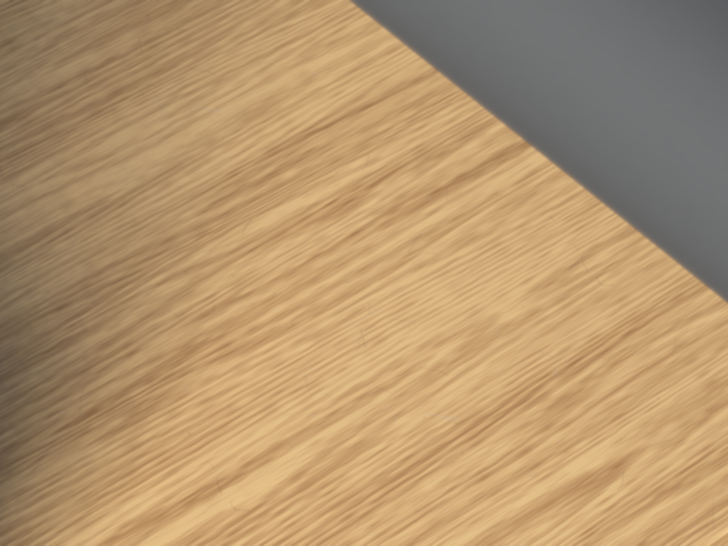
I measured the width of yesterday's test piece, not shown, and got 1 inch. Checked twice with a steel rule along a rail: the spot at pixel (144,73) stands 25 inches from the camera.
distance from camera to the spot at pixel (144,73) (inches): 25
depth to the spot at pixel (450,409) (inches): 22
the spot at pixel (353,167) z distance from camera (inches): 24
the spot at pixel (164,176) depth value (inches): 24
